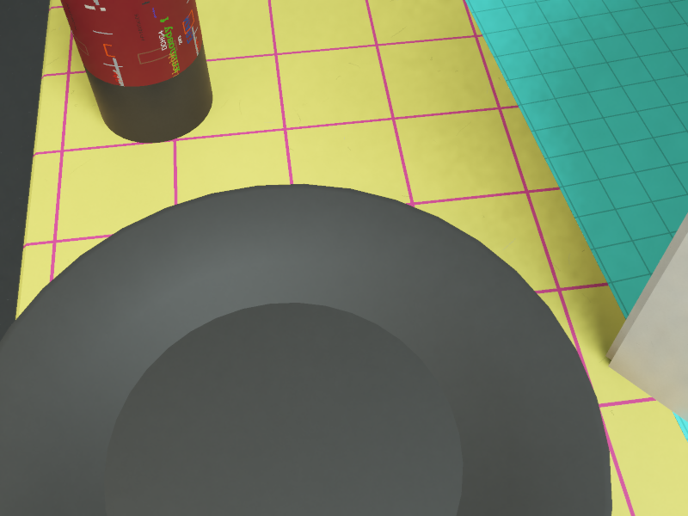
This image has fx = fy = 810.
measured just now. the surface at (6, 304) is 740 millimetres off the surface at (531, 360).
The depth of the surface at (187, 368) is 253 millimetres.
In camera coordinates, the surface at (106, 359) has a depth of 251 millimetres.
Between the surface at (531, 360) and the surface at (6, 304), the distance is 740 millimetres.
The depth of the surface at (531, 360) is 243 millimetres.
